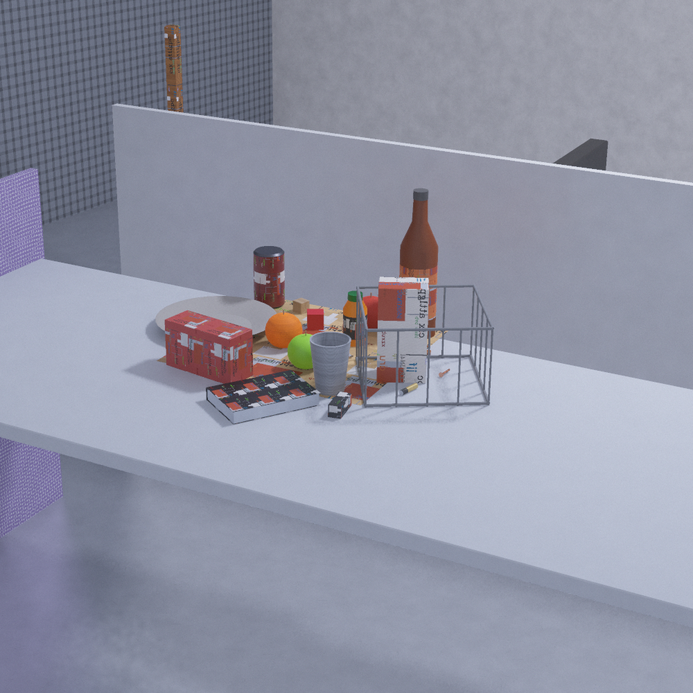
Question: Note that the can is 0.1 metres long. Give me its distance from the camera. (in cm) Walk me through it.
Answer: Physical size: about 10.0 cm (your figure)
Edge pixels: (268, 246), (268, 305)
Size in the image = 305 - 246 = 59 px
Focal length: about 1400 px
Distance = focal length * physical size / size in the image = 1400 * 10.0 / 59 = 237.3 cm
